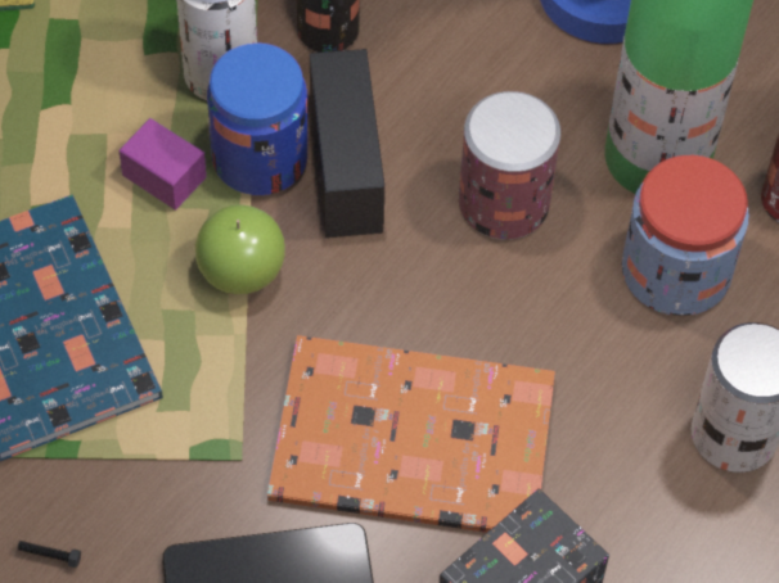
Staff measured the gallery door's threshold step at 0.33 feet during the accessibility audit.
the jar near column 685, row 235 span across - 0.3 feet
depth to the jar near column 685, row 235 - 5.7 feet
